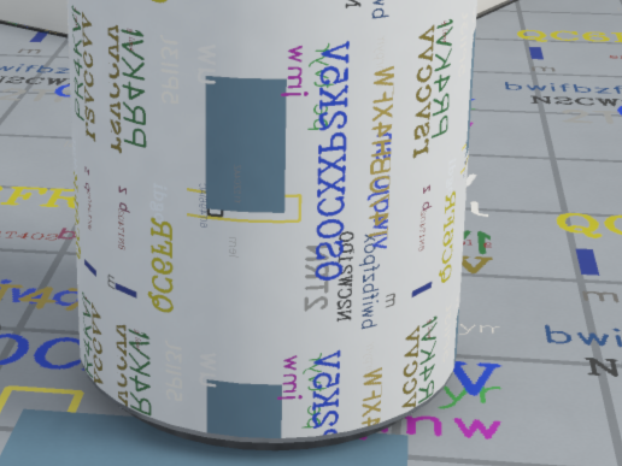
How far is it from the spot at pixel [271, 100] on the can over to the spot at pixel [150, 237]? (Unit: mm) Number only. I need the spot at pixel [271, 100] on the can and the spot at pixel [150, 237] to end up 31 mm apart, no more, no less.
34
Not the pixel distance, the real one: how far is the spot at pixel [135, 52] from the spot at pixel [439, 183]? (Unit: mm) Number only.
58
